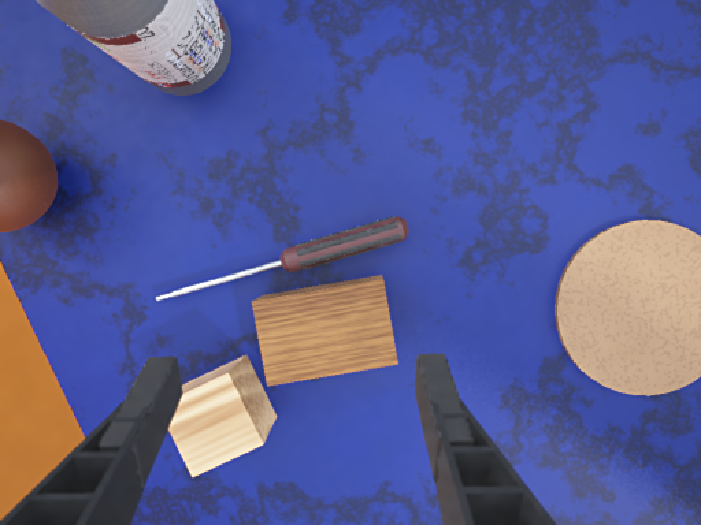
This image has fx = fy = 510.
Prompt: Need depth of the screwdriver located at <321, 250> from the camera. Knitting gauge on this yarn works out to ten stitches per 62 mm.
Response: 270 mm

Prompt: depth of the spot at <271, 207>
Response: 283 mm

